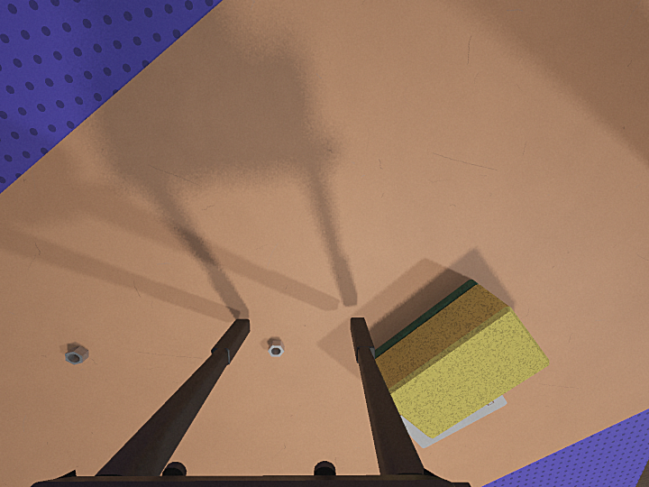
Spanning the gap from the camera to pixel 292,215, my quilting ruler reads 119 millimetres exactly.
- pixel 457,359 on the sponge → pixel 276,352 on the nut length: 98 millimetres
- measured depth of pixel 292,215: 119 millimetres
